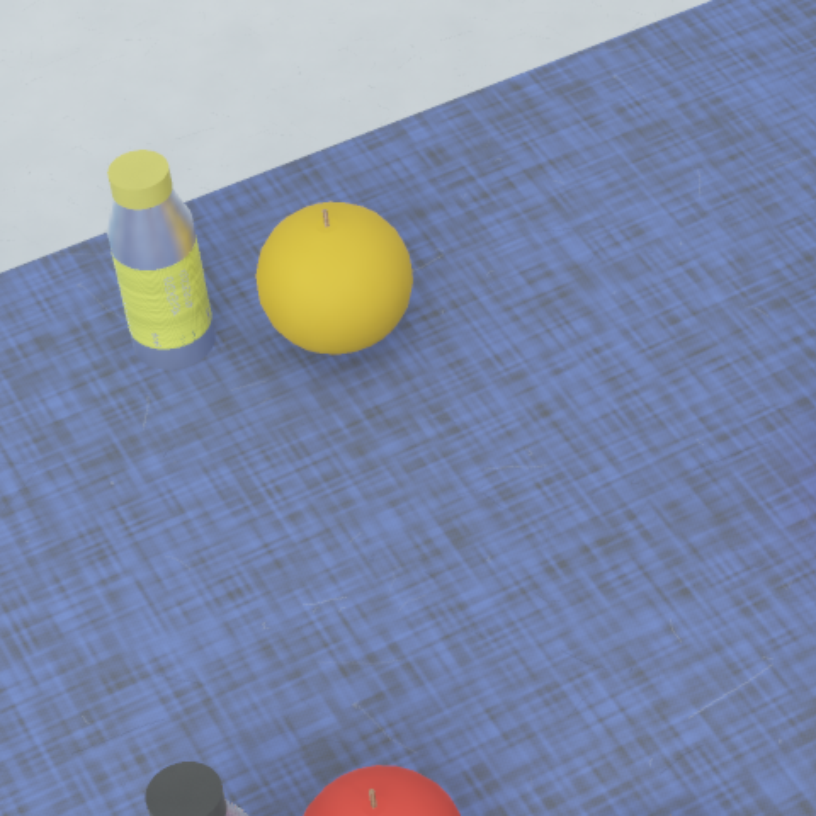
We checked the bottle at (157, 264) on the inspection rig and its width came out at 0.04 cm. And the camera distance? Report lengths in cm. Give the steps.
0.04 cm can't be right, so I'll go by the picture.
Actual size ≈ 4.1 cm
Endpoints: (116, 268), (198, 250)
Size in pixels = √((198 - 116)² + (268 - 250)²) = 84 px
Focal length ≈ 2670 px
Depth = focal length × actual size / size in pixels = 2670 × 4.1 / 84 = 130.3 cm
